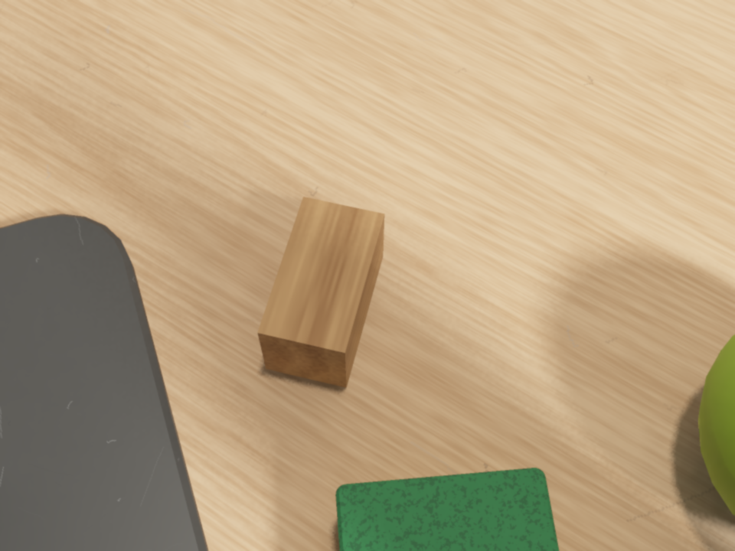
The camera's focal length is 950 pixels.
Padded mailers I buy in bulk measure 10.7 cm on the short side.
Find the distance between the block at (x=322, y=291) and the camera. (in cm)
28 cm.

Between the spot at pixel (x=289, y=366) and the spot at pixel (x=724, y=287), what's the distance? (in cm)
14.5 cm.

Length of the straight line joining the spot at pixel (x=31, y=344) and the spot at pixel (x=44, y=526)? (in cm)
5.7 cm.

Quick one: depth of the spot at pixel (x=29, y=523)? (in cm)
26.4 cm.

